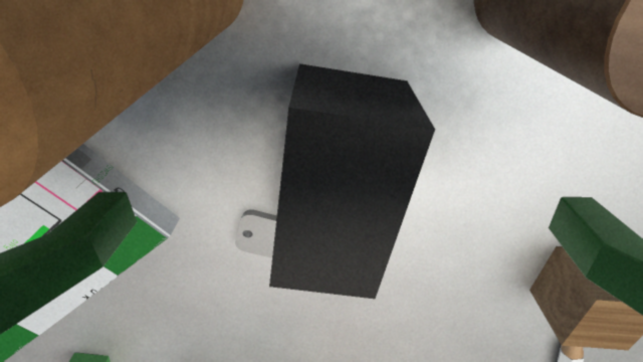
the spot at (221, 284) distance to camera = 0.163 meters.
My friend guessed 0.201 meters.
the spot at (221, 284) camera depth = 0.163 meters.
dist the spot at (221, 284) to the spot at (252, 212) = 0.046 meters.
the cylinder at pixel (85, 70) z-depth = 0.034 meters.
